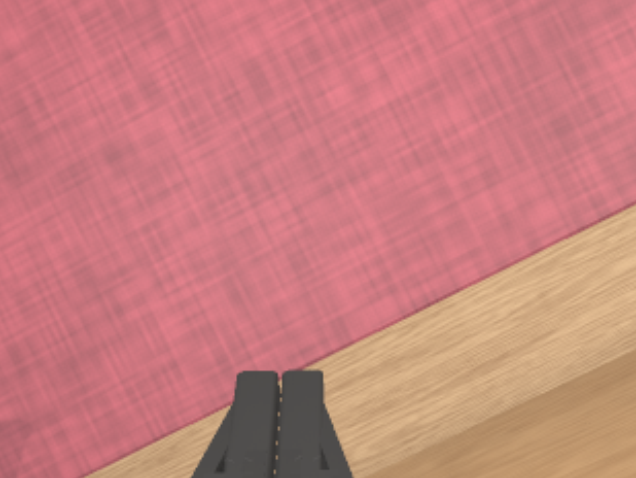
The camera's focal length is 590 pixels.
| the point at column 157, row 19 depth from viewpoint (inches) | 12 |
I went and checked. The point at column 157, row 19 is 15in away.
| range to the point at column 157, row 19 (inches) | 15 |
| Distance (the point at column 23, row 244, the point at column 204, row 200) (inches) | 5 |
